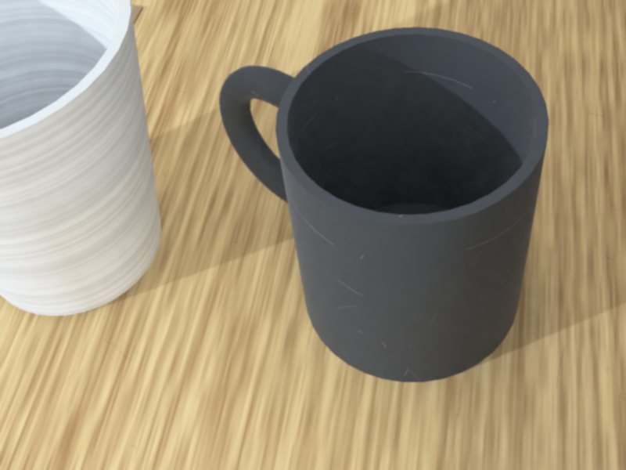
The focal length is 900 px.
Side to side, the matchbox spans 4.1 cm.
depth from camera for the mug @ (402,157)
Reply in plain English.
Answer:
29.2 cm.
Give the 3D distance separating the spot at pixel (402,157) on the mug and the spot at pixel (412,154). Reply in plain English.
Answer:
Close to 0.4 cm.
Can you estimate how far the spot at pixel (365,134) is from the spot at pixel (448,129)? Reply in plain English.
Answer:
I get 2.6 cm.
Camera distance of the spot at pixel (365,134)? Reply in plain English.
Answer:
Roughly 28 cm.
